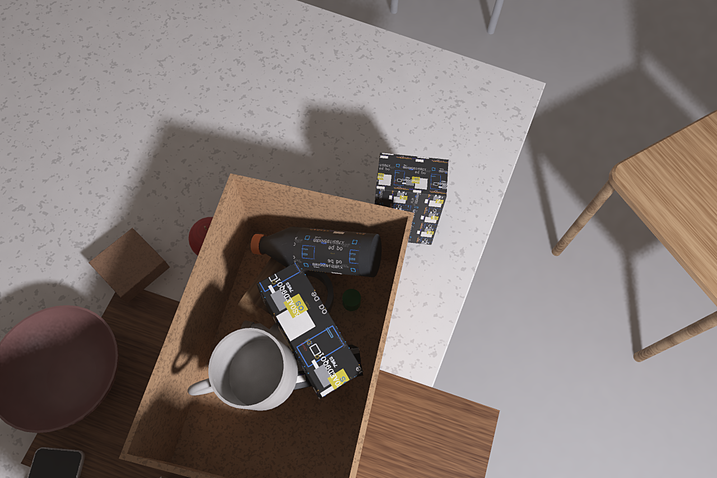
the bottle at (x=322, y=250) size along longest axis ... 19.2 centimetres
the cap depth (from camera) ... 85.4 centimetres
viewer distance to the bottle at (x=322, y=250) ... 76.7 centimetres
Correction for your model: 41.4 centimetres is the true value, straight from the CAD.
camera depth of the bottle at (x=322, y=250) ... 41.4 centimetres
